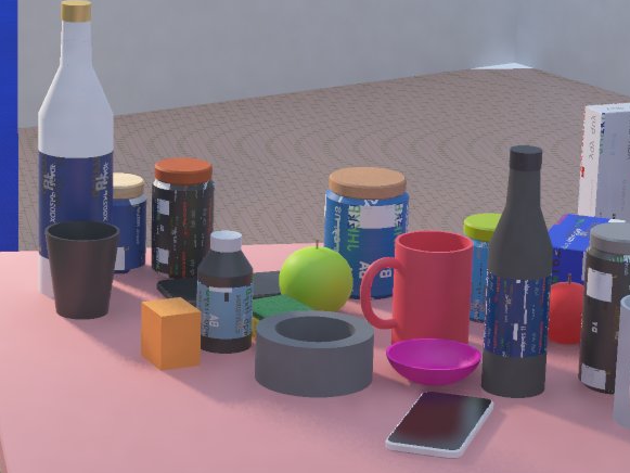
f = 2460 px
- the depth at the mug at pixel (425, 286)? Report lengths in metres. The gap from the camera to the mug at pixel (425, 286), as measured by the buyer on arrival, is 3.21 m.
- The camera is 3.21 m from the mug at pixel (425, 286).
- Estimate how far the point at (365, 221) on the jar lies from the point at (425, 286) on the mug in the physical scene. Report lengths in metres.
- Straight line: 0.24 m.
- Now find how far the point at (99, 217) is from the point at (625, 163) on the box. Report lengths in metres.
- I get 0.79 m.
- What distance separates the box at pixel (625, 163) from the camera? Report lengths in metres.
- It's 3.61 m away.
